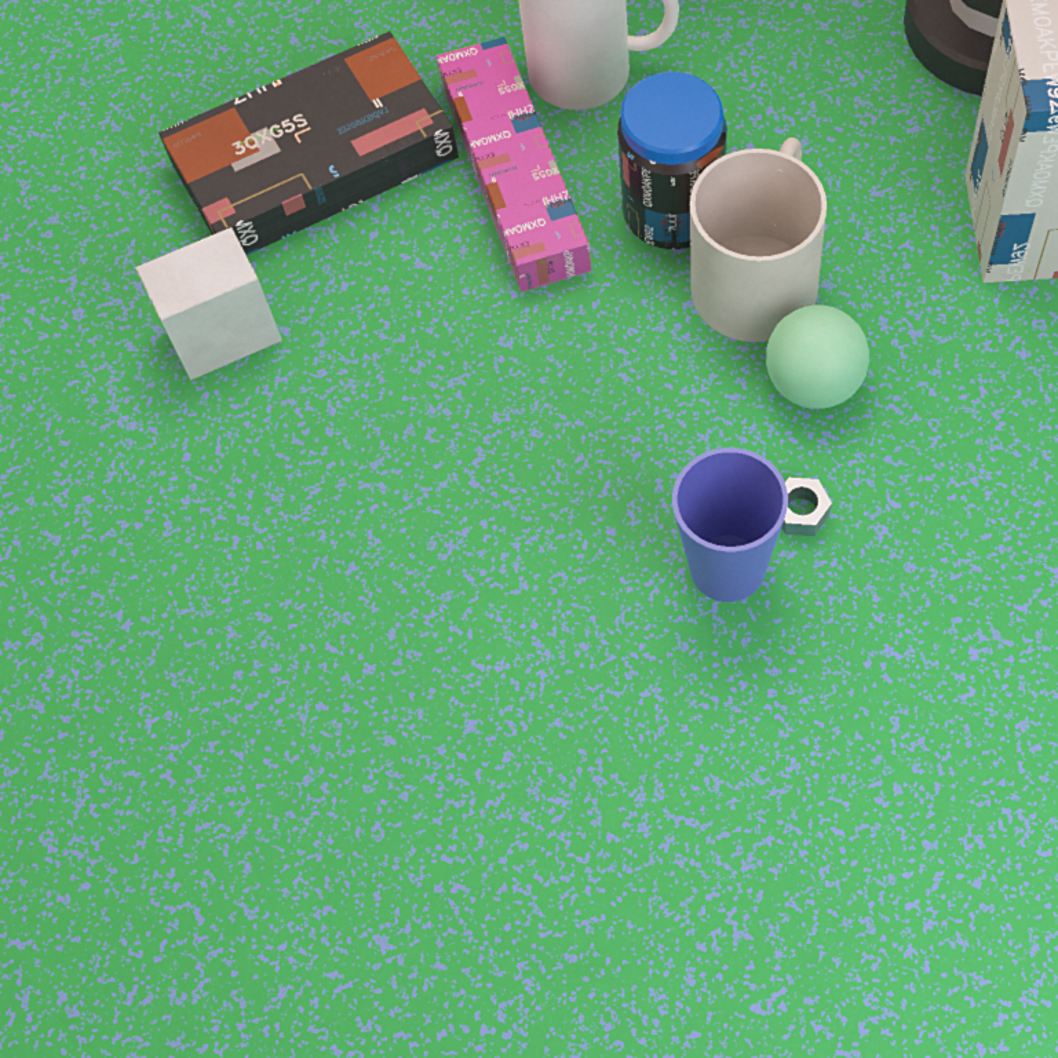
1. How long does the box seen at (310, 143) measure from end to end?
It's 18 cm long.
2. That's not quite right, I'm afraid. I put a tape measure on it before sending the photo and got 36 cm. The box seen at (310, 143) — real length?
The stated value is 36 cm.
